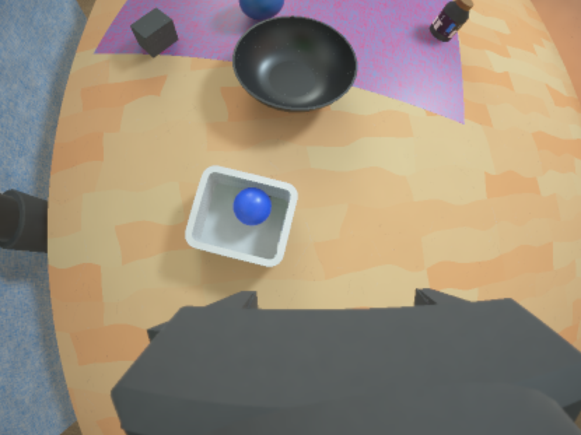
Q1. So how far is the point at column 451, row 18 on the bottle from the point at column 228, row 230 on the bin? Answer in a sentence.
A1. The vector from the point at column 451, row 18 on the bottle to the point at column 228, row 230 on the bin has a length of 49.8 centimeters.

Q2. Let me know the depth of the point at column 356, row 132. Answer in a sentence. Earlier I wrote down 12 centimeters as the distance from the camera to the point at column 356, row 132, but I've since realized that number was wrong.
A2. The camera sees the point at column 356, row 132 at a depth of 40 centimeters.

